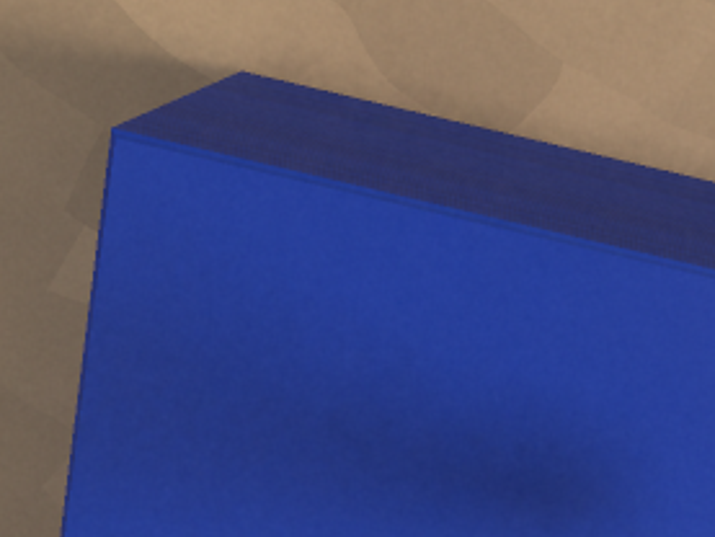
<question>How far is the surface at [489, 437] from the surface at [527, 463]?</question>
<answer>I get 0.005 m.</answer>
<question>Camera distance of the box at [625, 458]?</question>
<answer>0.132 m from the camera.</answer>
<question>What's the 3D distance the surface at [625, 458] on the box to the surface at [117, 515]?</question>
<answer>That's roughly 0.057 m.</answer>
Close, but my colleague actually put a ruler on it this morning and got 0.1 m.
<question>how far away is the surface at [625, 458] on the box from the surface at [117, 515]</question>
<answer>0.1 m</answer>
